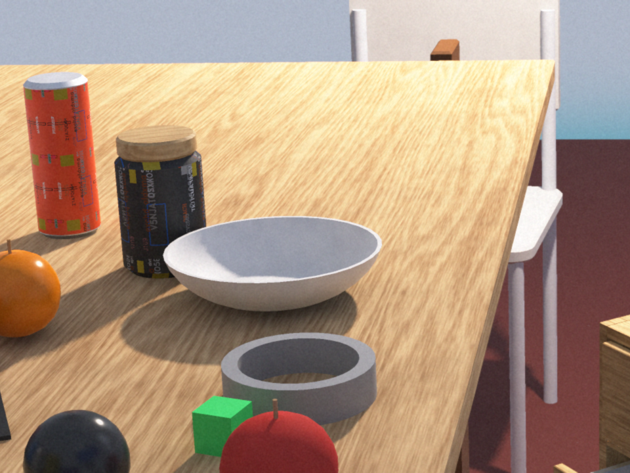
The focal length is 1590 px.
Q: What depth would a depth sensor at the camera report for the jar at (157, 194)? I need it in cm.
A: 120.3
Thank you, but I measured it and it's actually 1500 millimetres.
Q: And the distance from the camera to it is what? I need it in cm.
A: 150
